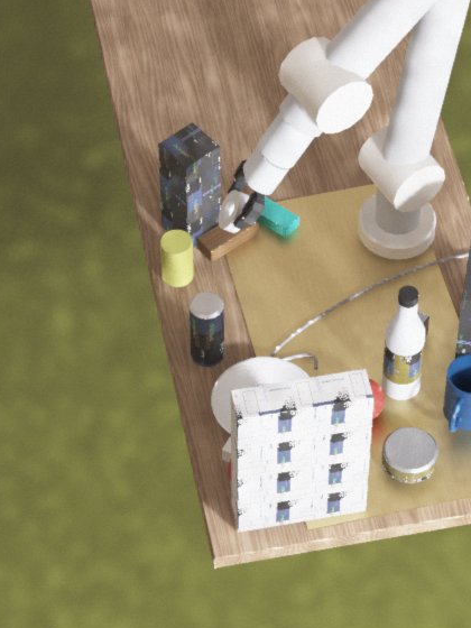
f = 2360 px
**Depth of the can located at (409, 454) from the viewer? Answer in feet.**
11.7 ft

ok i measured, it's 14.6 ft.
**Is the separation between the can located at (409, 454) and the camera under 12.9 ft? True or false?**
false

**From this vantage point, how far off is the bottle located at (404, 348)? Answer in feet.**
14.6 ft

